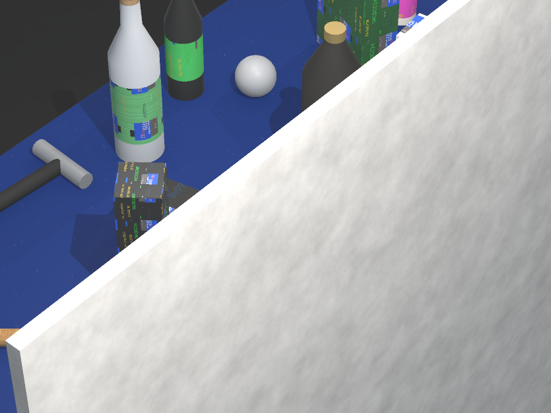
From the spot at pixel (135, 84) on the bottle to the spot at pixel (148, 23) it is 1.6 meters.
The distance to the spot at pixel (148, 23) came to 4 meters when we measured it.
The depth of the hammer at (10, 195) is 2.4 meters.
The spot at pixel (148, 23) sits 4 meters from the camera.
